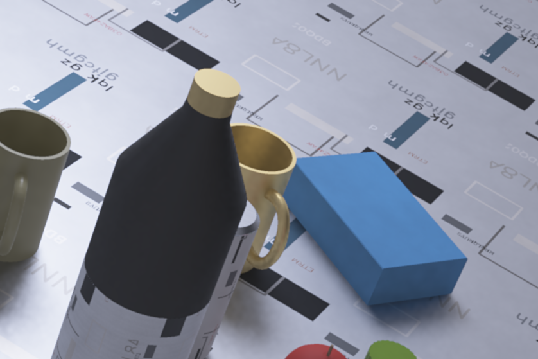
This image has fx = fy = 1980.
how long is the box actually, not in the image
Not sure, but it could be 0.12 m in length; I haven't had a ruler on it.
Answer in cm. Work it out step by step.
Distance from the camera ≈ 169.8 cm
Edges: (308, 156), (429, 296)
Apparent size = √((429 − 308)² + (296 − 156)²) = 185 px
Real size = distance from the camera × apparent size ÷ focal length = 169.8 × 185 ÷ 1980 = 15.9 cm
